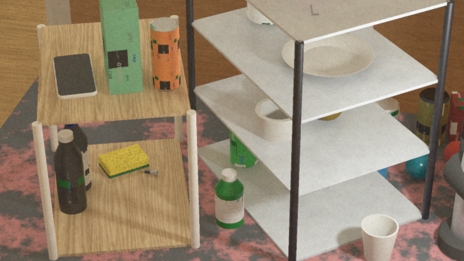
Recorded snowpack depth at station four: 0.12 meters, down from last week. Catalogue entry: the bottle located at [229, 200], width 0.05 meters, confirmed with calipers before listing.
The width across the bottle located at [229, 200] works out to 0.05 meters.
